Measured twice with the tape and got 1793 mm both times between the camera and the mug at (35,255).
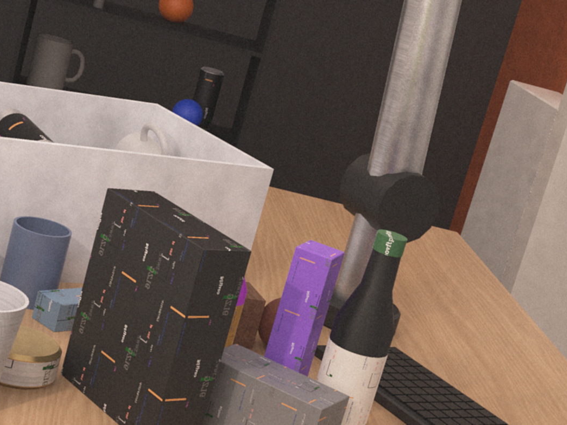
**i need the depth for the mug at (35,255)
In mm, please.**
1793

